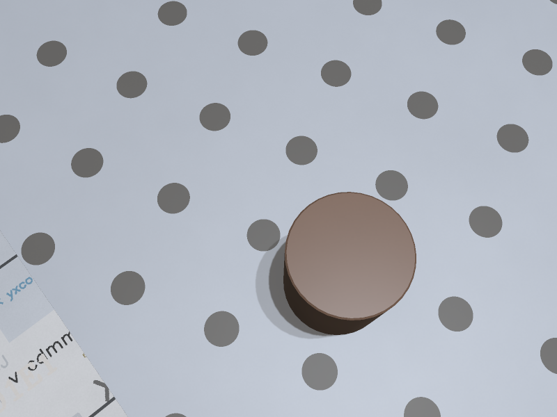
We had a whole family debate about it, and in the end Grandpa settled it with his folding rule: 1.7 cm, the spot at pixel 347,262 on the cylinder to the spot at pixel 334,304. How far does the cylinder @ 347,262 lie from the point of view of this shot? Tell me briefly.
That's 21.5 cm.
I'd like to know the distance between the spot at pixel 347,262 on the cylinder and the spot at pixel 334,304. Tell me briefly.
According to the information above, 1.7 cm.
